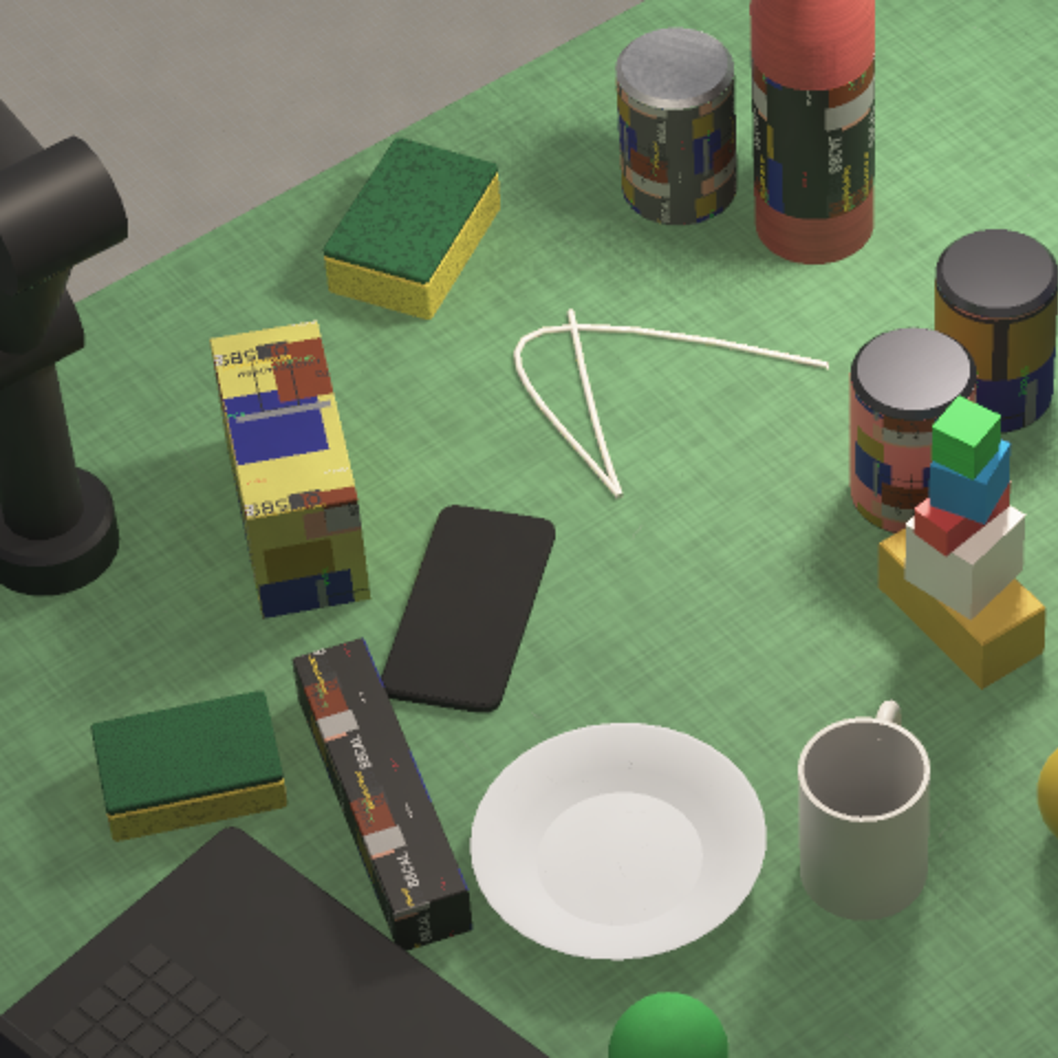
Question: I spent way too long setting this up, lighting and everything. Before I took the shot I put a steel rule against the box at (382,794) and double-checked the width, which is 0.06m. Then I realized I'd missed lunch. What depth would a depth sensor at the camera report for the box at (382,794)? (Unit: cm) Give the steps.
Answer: Physical size ≈ 6.0 cm (your figure)
Endpoints: (341, 810), (421, 778)
Apparent size = sqrt((421 - 341)^2 + (810 - 778)^2) = 86 px
Focal length ≈ 4330 px
Distance = focal length * physical size / apparent size = 4330 * 6.0 / 86 = 302.1 cm
